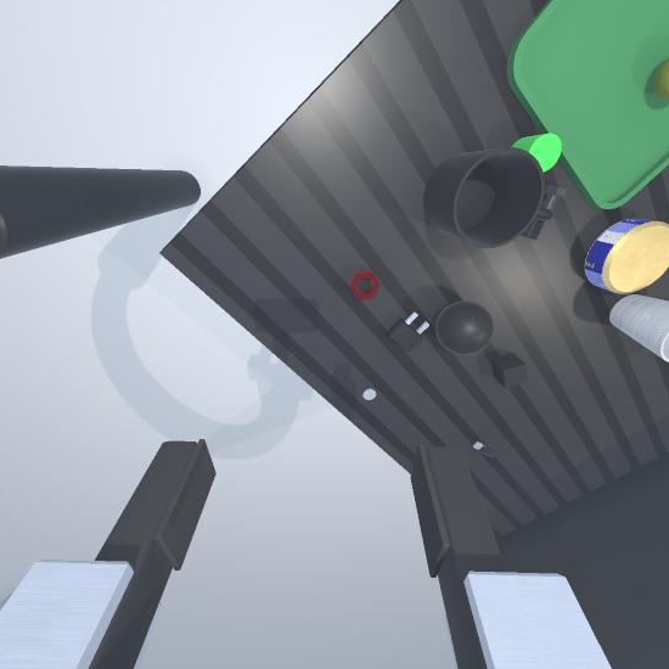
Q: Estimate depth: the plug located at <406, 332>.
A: 39.7cm
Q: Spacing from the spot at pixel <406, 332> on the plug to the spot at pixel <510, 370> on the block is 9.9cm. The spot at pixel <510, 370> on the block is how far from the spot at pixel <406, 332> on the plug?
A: 9.9cm
